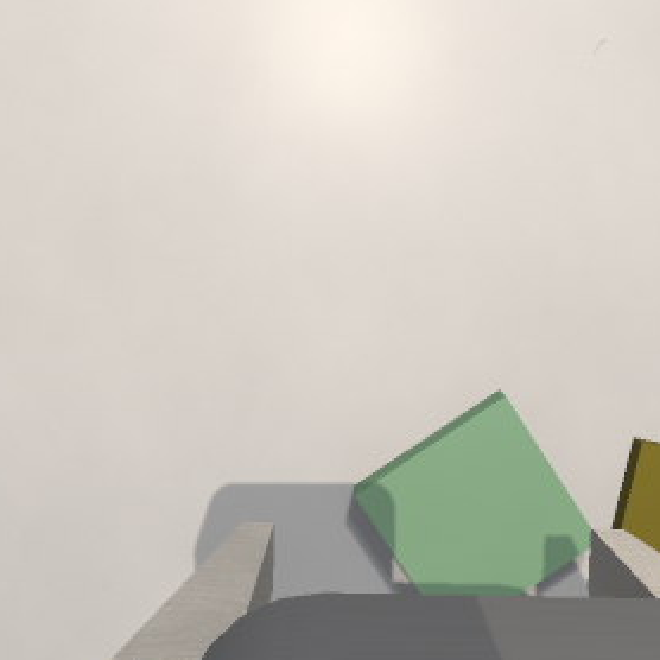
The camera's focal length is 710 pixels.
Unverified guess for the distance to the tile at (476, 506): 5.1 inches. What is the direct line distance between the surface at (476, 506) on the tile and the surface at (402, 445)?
about 0.9 inches
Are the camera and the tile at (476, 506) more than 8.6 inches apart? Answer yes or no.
no
